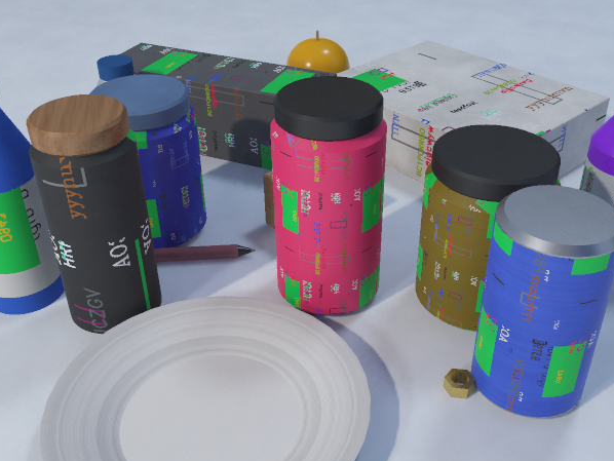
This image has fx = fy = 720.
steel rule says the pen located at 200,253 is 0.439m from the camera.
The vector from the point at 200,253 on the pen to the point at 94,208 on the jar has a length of 0.108m.
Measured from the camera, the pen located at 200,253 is 0.439m away.
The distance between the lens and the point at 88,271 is 0.359m.
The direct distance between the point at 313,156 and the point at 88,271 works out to 0.126m.
